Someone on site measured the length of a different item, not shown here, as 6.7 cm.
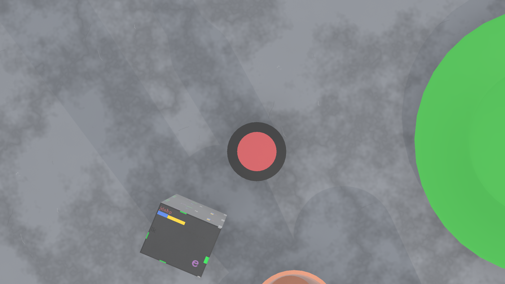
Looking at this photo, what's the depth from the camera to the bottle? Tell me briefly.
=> About 94.2 cm from the camera.
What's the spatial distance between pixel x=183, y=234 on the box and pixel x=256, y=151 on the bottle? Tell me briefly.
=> approx 11.1 cm
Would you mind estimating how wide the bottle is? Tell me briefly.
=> About 4.6 cm across.
